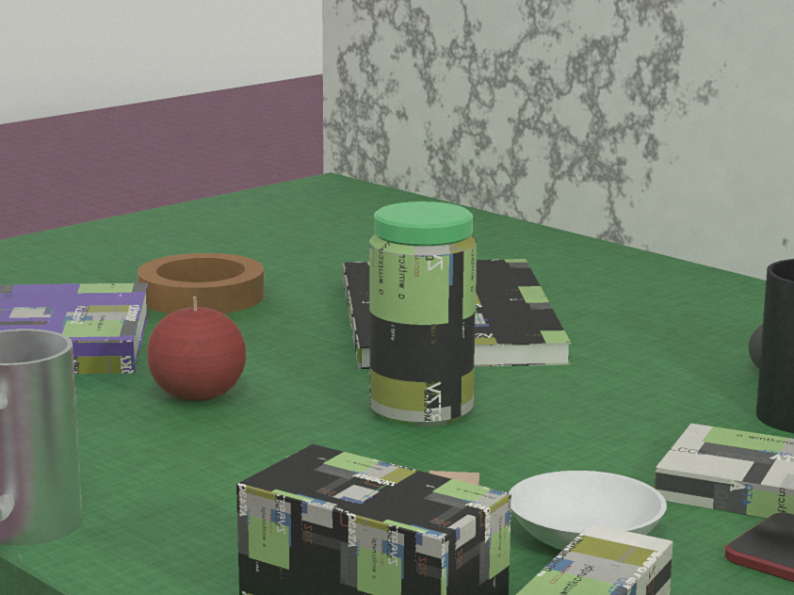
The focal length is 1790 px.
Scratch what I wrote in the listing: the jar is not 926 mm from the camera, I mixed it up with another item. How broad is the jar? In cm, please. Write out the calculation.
Depth ≈ 122.3 cm
Opposite edges: (369, 313), (475, 313)
Span in the image = 475 − 369 = 106 px
Real span = depth × span in the image ÷ focal length = 122.3 × 106 ÷ 1790 = 7.2 cm
